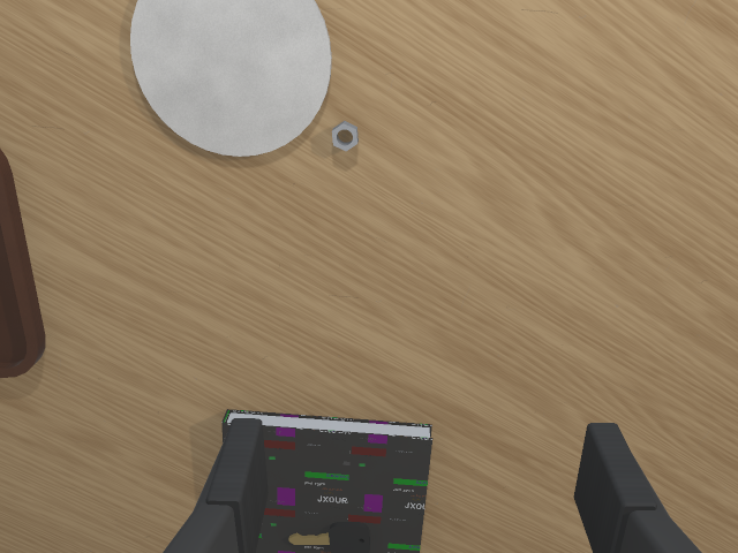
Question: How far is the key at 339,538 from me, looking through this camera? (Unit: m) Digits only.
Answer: 0.45

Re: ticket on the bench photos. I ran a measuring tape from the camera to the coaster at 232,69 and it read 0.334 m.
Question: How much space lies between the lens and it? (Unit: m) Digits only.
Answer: 0.334

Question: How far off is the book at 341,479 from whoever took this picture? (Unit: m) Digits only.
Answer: 0.432

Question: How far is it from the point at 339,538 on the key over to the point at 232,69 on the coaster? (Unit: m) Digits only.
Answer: 0.31

